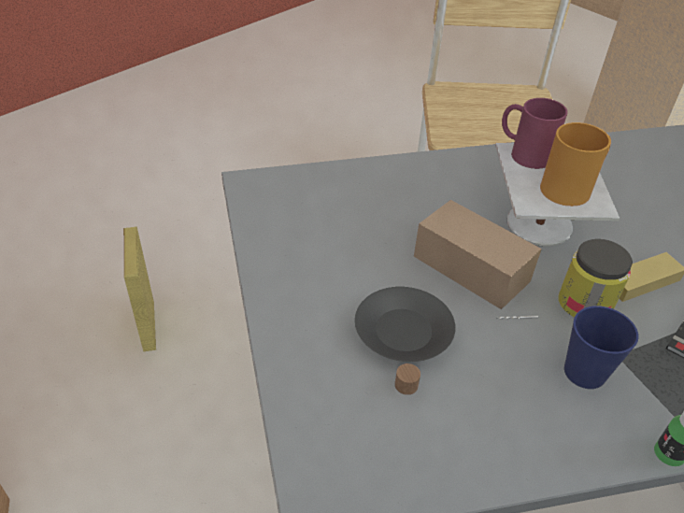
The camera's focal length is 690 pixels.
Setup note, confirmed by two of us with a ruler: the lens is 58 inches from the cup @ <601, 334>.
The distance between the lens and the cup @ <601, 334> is 58 inches.
